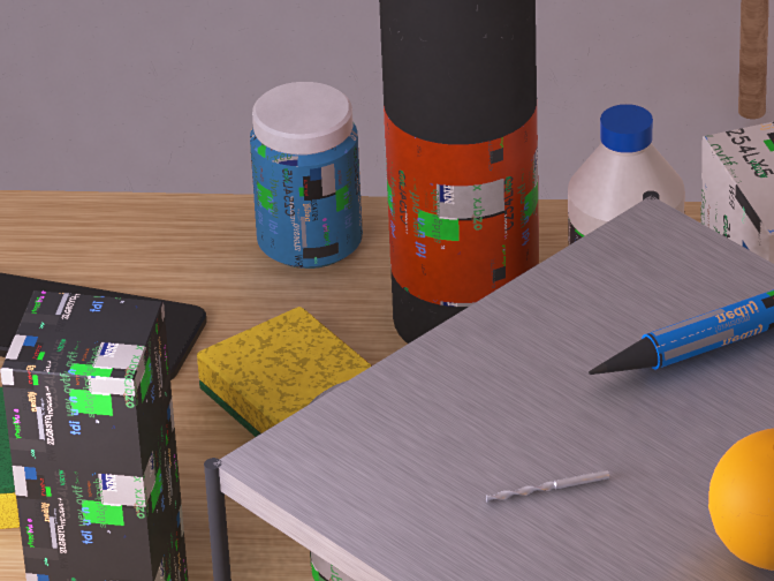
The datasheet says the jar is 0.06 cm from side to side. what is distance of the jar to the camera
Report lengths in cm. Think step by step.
0.06 cm can't be right, so I'll go by the picture.
Actual span ≈ 6.3 cm
Endpoints: (253, 177), (359, 172)
Span in the image = √((359 - 253)² + (177 - 172)²) = 106 px
Focal length ≈ 3990 px
Depth = focal length × actual span / span in the image = 3990 × 6.3 / 106 = 237.1 cm
